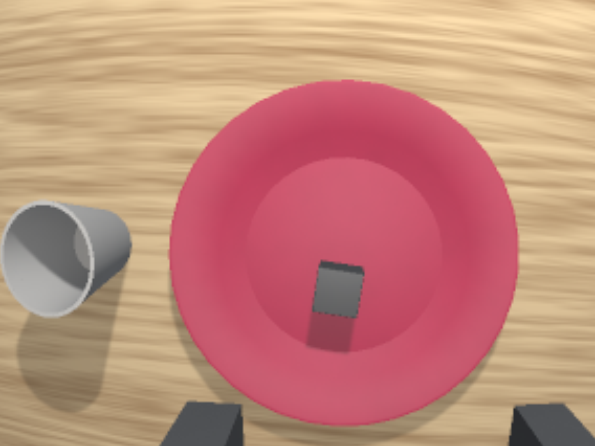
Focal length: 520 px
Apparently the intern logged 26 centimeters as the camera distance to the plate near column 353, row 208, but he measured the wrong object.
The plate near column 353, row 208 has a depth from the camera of 39 centimeters.
